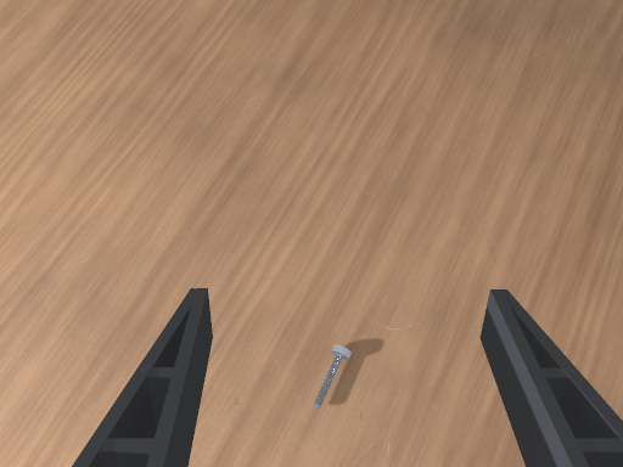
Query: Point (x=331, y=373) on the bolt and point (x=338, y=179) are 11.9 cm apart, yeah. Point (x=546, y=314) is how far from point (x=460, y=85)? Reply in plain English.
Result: It comes to 15.8 cm.
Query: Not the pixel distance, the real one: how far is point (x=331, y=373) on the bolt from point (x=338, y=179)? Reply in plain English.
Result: 11.9 cm
